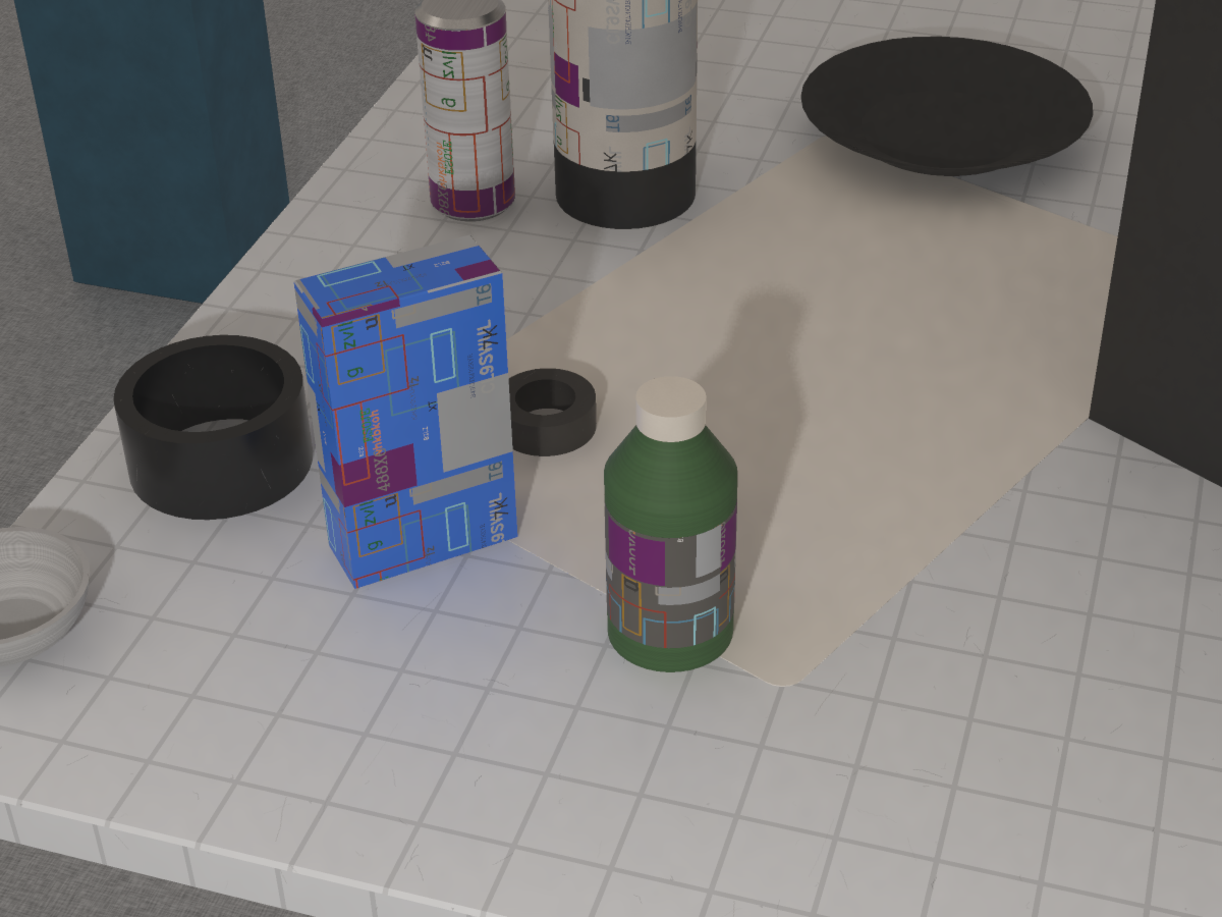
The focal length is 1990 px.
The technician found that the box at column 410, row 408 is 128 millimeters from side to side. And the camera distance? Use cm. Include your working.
True span = 12.8 cm, as given
Endpoints: (312, 425), (509, 398)
Apparent span = √((509 − 312)² + (425 − 398)²) = 199 px
Distance from the camera = focal length × true span ÷ apparent span = 1990 × 12.8 ÷ 199 = 128.0 cm
